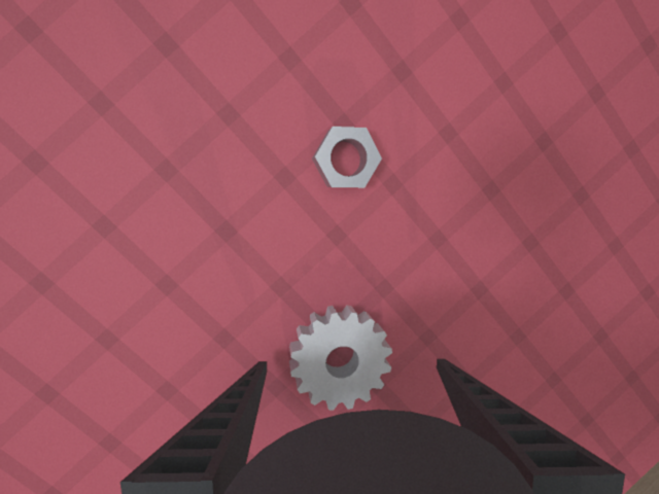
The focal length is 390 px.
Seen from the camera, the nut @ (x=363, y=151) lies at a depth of 17.6 centimeters.
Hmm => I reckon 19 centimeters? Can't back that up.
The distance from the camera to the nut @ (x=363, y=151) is 17.6 centimeters.
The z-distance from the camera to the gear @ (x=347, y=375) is 19 centimeters.
